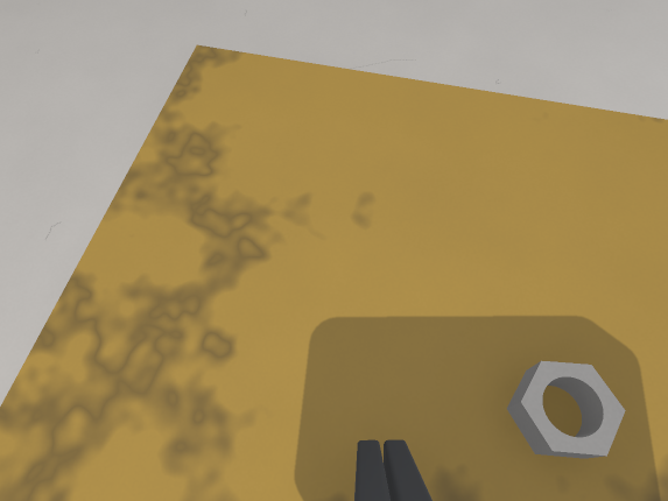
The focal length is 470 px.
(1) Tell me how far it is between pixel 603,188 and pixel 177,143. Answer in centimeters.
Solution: Straight line: 13.3 cm.
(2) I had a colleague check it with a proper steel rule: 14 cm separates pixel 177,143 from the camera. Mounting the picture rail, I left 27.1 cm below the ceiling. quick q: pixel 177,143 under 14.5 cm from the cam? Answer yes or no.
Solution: Yes.
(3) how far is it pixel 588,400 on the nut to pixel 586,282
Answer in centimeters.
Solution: It comes to 3.1 cm.
